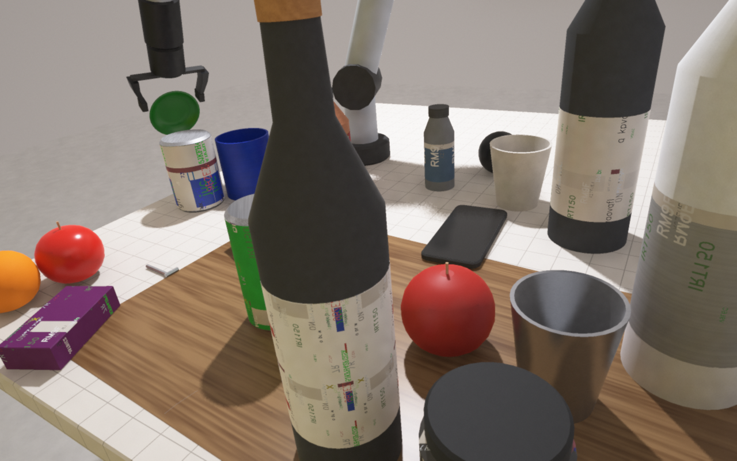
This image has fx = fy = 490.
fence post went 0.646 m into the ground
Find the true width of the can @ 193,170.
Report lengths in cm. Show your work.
Distance from the camera ≈ 73.3 cm
Edges: (168, 176), (218, 165)
Apparent size = √((218 − 168)² + (176 − 165)²) = 51 px
Actual size = distance from the camera × apparent size ÷ focal length = 73.3 × 51 ÷ 490 = 7.6 cm
